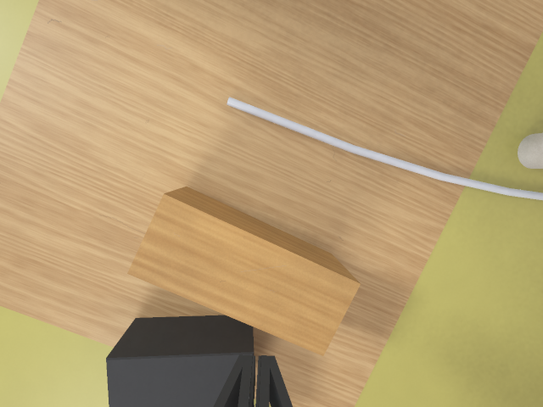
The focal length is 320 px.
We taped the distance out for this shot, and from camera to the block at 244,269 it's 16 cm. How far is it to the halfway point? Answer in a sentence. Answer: That would be 8 cm.
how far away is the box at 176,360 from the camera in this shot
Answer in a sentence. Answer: The depth is 17 cm.
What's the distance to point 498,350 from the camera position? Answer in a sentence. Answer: The depth is 24 cm.
